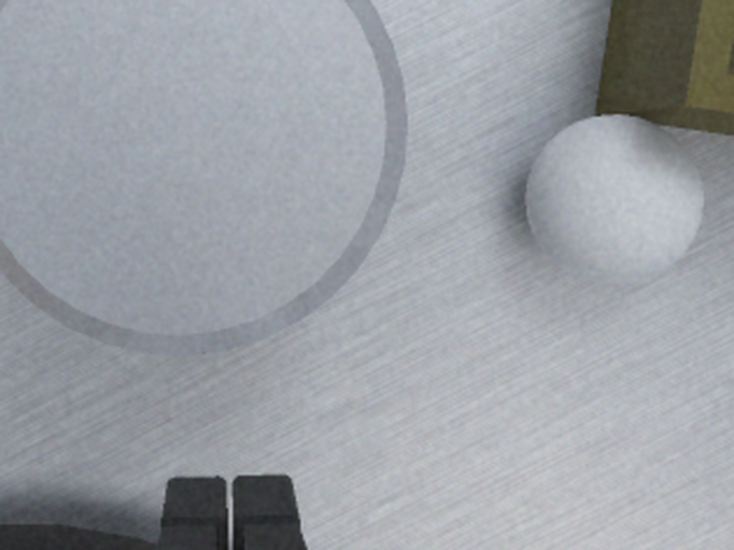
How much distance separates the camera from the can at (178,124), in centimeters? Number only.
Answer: 18.2
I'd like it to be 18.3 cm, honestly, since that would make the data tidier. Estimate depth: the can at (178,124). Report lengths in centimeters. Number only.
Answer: 18.2
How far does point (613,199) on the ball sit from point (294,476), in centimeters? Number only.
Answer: 10.6
